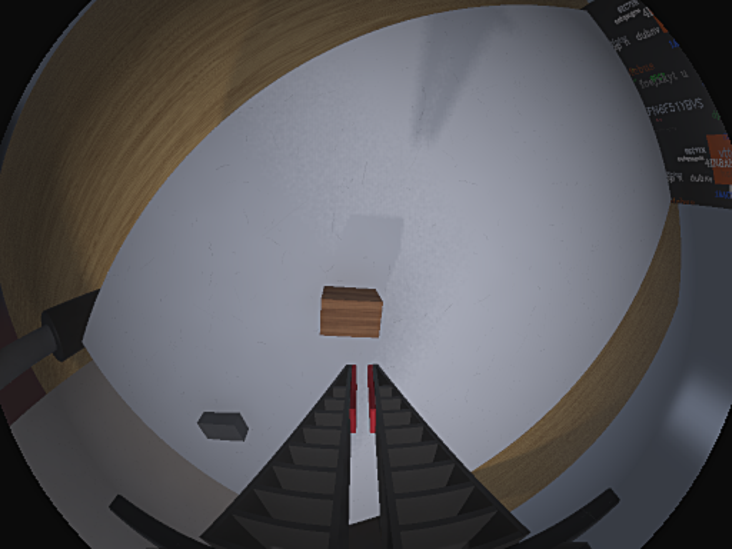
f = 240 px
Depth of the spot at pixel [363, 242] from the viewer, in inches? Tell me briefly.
That's 7 in.
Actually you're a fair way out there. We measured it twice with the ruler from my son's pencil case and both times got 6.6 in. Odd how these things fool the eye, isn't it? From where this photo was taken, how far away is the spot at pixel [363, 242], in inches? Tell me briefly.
Depth: 6.6 in.
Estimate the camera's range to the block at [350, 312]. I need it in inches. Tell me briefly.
That's 5.6 in.
